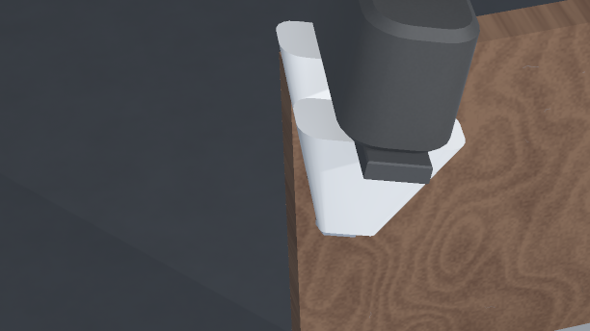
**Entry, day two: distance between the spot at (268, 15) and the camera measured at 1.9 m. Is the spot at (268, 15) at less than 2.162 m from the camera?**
Yes

